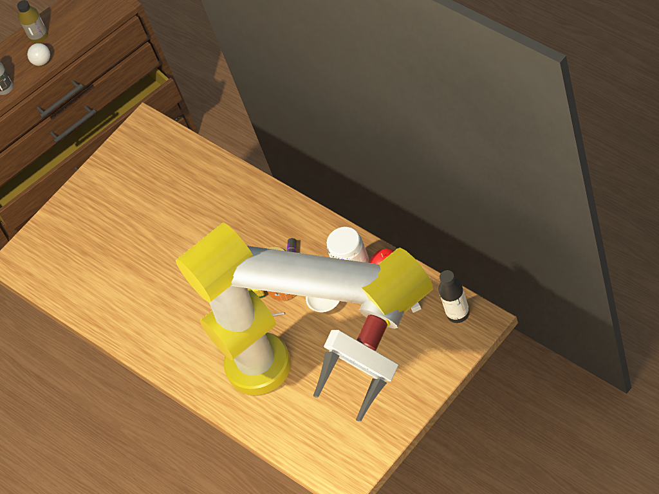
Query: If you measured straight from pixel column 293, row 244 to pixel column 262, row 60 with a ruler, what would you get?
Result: 0.59 m
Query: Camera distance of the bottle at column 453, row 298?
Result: 4.31 m
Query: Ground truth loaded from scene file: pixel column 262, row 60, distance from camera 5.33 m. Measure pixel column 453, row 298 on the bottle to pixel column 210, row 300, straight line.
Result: 0.61 m
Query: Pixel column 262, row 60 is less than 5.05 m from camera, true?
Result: no
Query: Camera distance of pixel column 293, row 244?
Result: 4.91 m
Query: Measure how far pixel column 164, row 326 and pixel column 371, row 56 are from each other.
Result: 0.8 m
